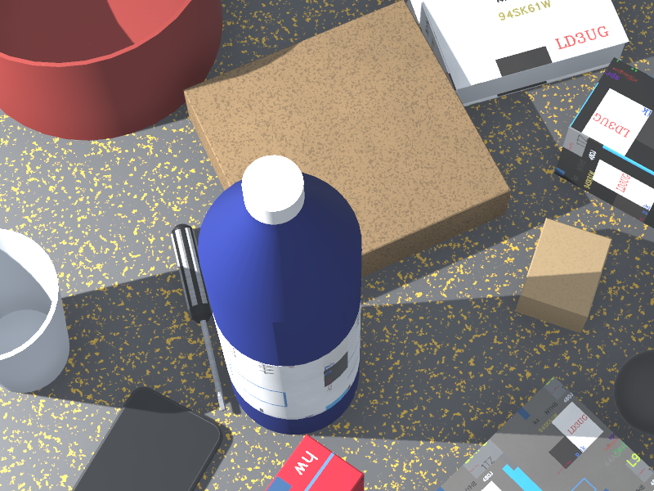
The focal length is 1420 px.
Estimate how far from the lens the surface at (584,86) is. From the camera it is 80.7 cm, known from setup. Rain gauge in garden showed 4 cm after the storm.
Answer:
80.7 cm.
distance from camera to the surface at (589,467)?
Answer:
It's 70.2 cm away.
